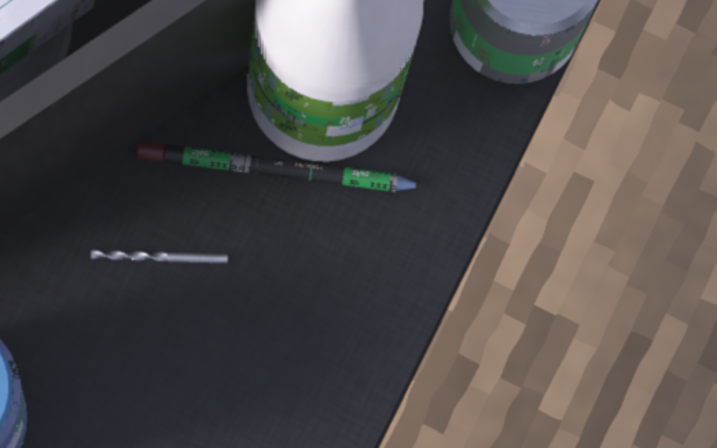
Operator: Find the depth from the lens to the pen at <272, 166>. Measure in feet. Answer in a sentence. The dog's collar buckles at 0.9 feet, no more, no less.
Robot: Relative to the camera, the pen at <272, 166> sits at a depth of 6.8 feet.
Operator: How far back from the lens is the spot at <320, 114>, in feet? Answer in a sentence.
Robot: The distance from the camera to the spot at <320, 114> is 6.4 feet.
